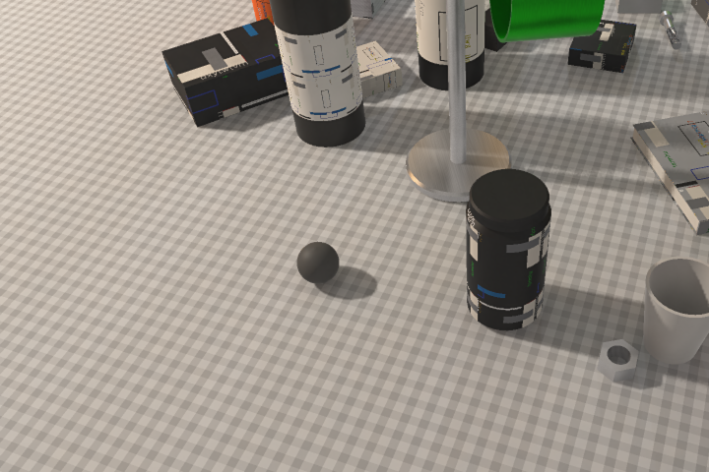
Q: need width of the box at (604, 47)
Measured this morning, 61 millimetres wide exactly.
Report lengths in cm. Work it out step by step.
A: True span = 6.1 cm (your figure)
No estimate is needed, so the answer is 6.1 cm.
